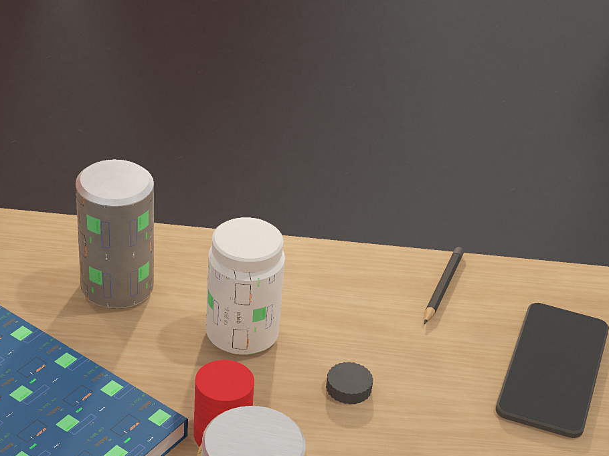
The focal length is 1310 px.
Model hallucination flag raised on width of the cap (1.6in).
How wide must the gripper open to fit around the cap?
1.5in.

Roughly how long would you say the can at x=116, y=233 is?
5.2in.

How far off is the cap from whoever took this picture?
43.6in.

